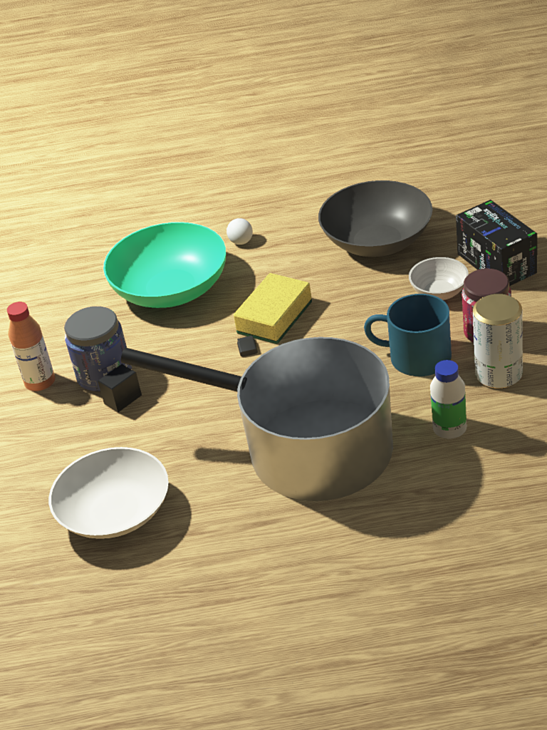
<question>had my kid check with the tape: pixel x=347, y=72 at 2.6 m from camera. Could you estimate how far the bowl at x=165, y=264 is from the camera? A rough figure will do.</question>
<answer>~2.2 m.</answer>
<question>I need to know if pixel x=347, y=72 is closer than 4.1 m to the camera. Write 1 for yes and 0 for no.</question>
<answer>1</answer>
